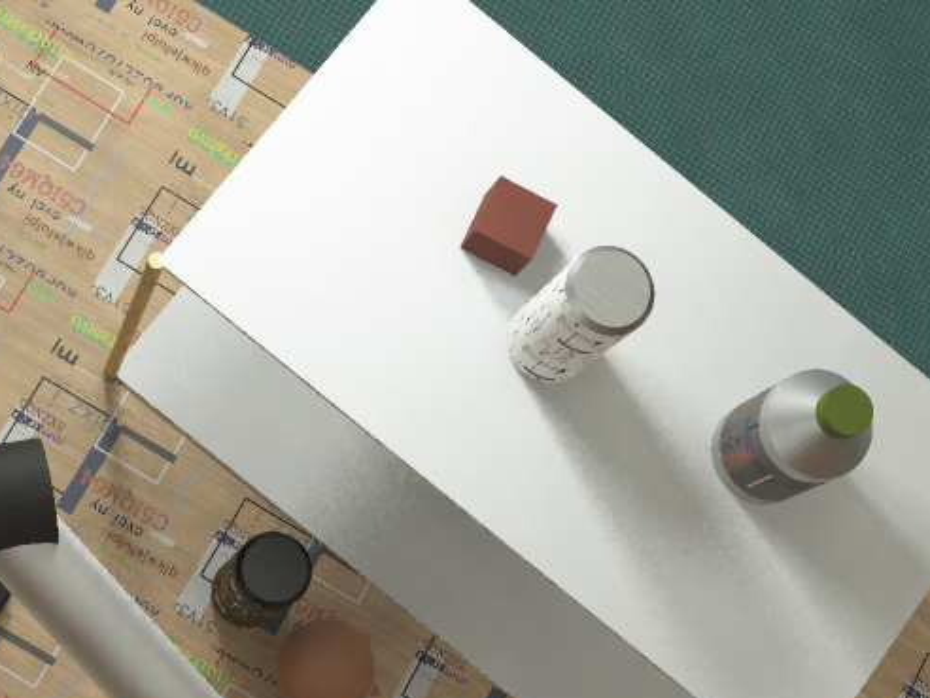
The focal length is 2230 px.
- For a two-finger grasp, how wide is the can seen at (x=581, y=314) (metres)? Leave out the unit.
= 0.05
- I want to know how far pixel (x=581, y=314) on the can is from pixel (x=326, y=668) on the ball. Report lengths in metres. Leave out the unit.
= 0.42
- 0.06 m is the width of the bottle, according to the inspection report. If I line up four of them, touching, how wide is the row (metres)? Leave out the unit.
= 0.24
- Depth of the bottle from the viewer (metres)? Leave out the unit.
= 1.23
